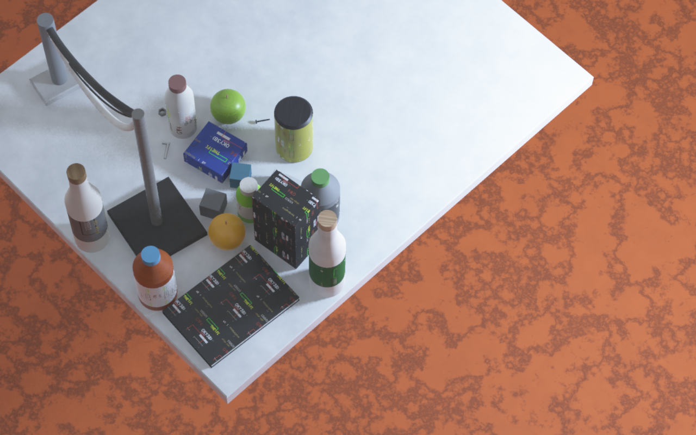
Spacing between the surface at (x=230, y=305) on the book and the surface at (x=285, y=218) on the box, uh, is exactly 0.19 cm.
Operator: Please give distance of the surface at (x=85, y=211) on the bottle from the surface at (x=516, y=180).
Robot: about 1.3 meters
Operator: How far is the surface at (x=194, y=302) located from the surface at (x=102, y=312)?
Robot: about 0.84 meters
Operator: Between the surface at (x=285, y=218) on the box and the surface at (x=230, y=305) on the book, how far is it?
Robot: It looks closer to 0.19 meters, so I'd double-check that 0.19 cm.
